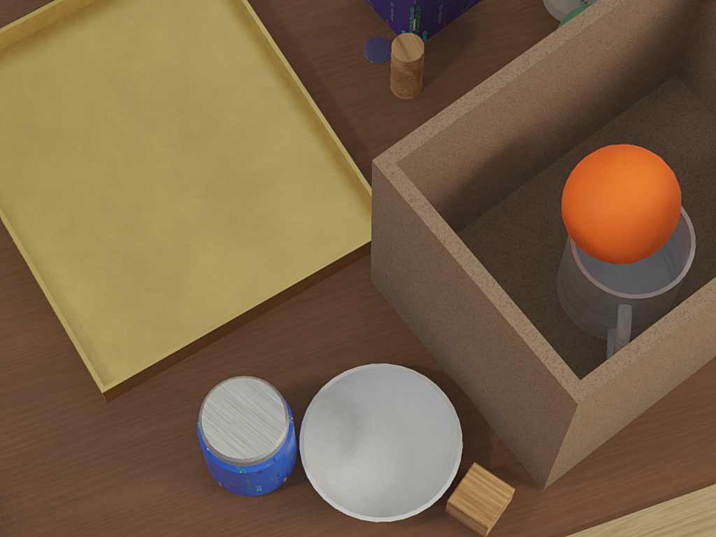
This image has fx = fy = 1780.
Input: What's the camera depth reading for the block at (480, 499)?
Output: Looks like 122.6 cm.
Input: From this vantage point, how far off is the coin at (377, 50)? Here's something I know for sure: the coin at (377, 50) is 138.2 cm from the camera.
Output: You said it's 138.2 cm.
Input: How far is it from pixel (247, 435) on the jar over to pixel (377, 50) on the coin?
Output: Straight line: 35.7 cm.
